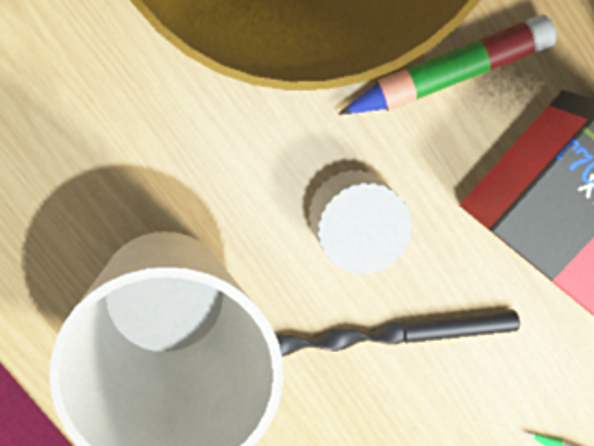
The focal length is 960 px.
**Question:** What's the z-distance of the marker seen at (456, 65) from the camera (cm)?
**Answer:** 38.2 cm.

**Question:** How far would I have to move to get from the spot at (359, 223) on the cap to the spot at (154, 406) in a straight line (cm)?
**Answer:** 10.7 cm.

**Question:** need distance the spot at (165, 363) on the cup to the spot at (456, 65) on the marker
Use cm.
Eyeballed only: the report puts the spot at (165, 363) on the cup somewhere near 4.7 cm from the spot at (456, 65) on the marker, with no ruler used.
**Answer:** 16.5 cm.

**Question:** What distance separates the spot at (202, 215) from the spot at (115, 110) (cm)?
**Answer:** 5.6 cm.

